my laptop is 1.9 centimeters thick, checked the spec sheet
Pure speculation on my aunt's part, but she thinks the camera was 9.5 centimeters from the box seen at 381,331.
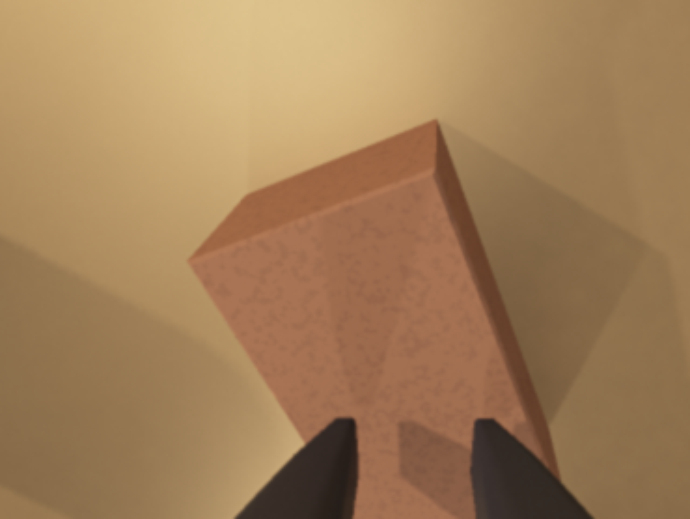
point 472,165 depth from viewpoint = 13.1 centimeters.
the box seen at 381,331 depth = 10.9 centimeters.
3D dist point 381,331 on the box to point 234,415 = 8.5 centimeters.
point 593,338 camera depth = 14.5 centimeters.
